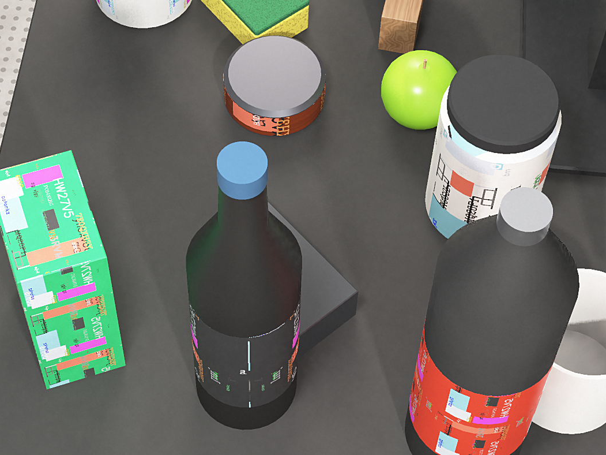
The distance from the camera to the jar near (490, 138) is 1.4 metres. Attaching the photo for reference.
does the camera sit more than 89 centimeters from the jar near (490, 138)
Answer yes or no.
yes
